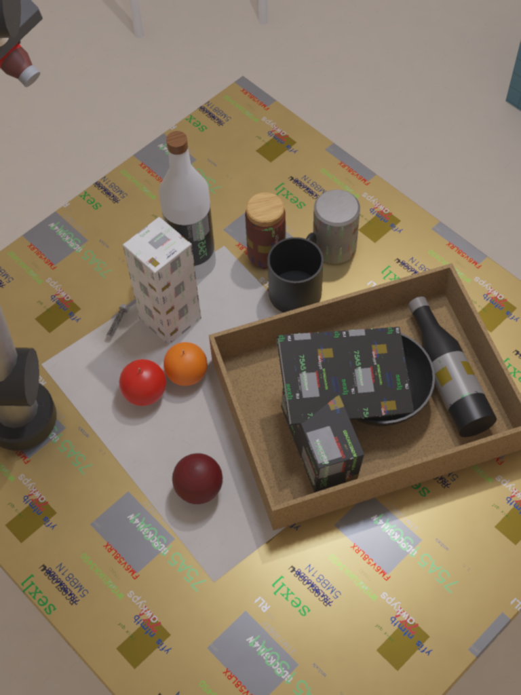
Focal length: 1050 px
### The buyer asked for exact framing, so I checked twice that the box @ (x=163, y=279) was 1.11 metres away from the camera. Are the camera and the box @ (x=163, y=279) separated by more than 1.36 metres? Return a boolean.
False

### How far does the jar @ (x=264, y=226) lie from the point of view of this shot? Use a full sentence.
The distance between the lens and the jar @ (x=264, y=226) is 1.19 metres.

